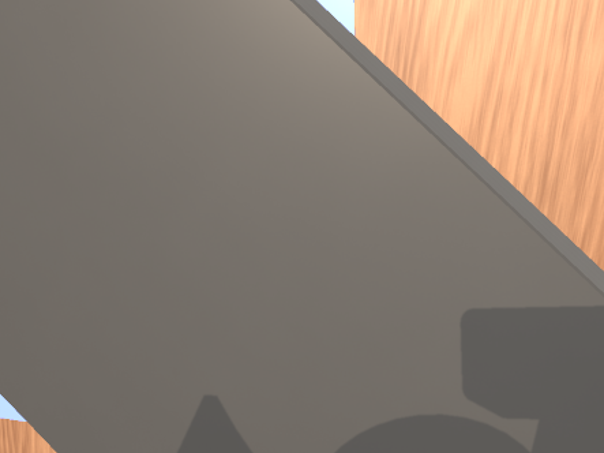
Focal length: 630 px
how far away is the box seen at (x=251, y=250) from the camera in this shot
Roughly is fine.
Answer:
21 cm
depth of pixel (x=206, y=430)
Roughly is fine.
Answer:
23 cm
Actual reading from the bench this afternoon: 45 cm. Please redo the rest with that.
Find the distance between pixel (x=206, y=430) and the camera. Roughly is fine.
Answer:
45 cm
